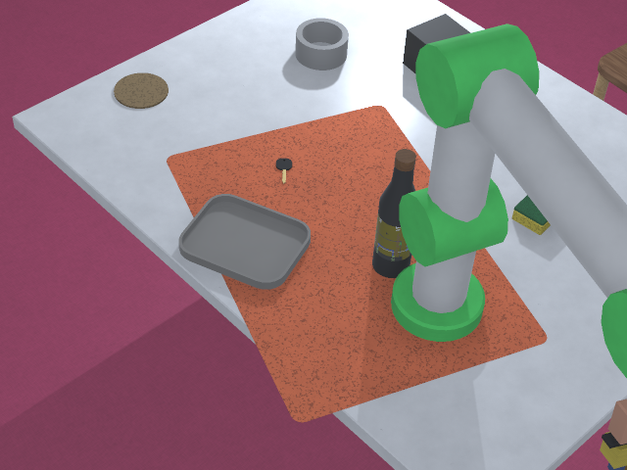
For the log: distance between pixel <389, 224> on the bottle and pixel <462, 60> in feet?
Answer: 1.3 ft
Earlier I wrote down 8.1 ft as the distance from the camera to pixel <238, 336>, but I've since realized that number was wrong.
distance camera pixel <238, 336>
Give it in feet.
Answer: 8.5 ft
